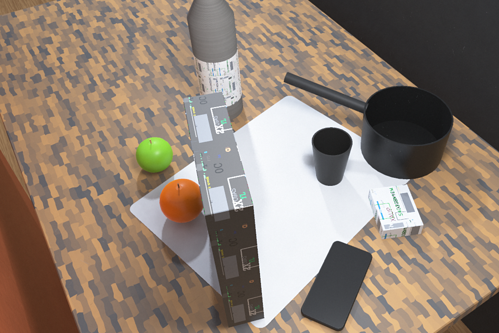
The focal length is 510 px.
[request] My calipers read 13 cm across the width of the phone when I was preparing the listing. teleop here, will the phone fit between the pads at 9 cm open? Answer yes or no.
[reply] no
